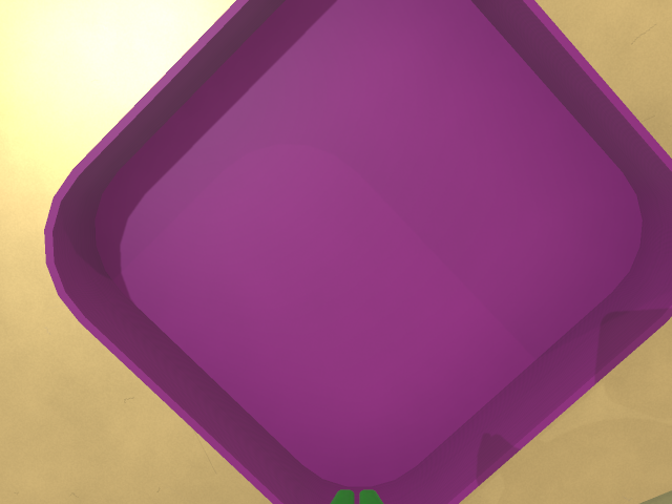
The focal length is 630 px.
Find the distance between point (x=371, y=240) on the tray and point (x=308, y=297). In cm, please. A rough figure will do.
3

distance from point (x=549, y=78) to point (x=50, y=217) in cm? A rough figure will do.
18

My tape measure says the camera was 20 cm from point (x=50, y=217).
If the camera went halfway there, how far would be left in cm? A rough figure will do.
10

